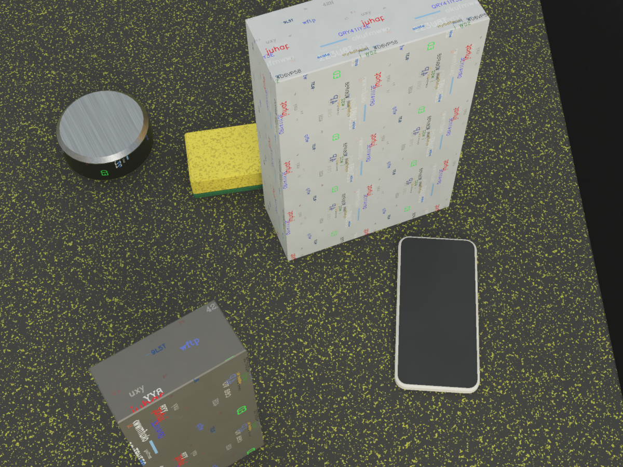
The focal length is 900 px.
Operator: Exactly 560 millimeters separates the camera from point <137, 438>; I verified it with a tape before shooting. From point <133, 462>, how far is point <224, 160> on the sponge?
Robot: 275 millimeters
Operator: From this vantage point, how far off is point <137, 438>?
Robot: 560 millimeters
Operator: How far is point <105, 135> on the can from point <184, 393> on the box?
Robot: 351 millimeters
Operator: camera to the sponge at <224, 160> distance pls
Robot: 815 millimeters
